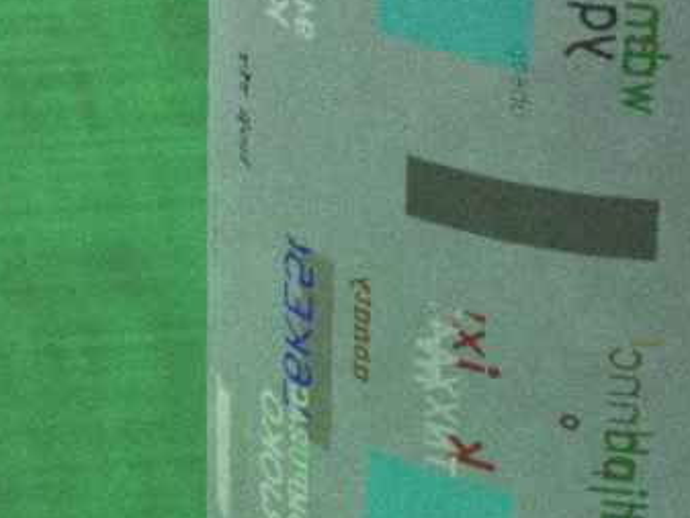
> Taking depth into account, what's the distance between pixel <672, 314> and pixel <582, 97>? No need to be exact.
2cm
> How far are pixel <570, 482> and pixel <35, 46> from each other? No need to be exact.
21cm
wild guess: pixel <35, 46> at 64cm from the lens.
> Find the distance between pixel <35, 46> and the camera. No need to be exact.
63cm
